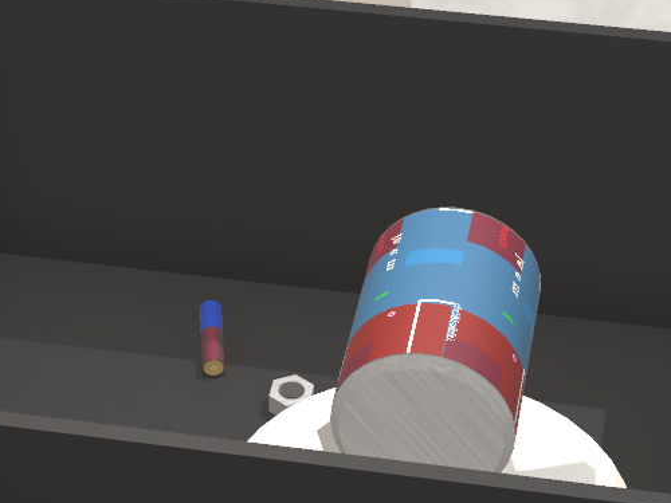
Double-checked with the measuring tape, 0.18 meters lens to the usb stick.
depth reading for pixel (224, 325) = 1.264 meters
